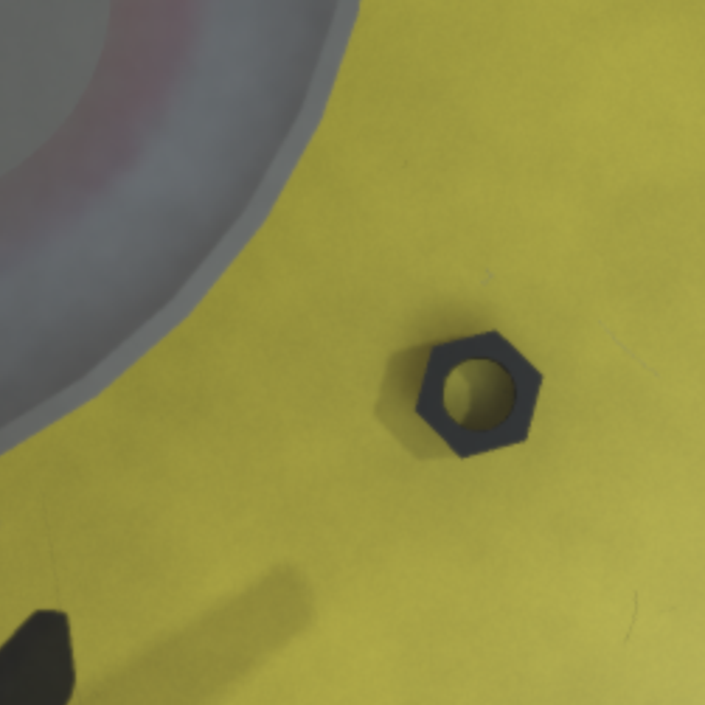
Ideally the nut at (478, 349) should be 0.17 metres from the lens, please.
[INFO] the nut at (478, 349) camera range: 0.191 metres
